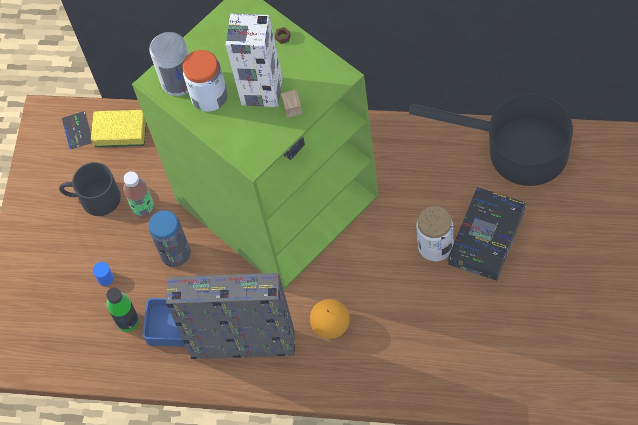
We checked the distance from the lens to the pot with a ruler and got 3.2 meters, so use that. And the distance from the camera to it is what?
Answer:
3.2 meters
